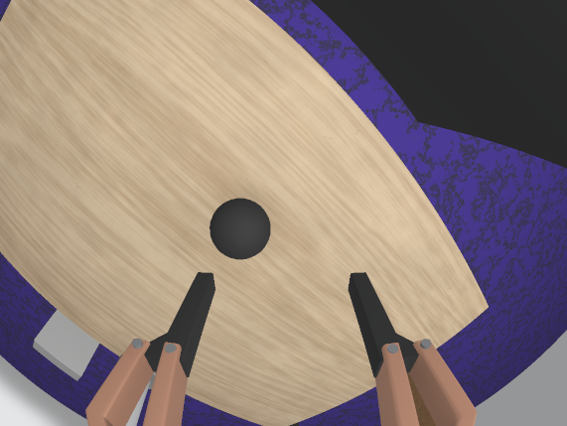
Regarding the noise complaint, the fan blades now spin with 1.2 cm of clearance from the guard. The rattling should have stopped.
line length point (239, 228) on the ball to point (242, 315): 16 cm.
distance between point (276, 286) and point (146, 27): 31 cm.
